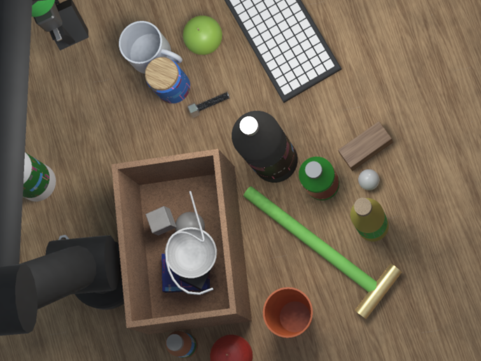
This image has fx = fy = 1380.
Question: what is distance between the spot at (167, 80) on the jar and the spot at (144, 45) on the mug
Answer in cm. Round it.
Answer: About 17 cm

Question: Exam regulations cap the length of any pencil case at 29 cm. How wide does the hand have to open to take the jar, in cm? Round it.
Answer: About 6 cm

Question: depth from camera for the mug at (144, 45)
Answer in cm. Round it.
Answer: About 274 cm

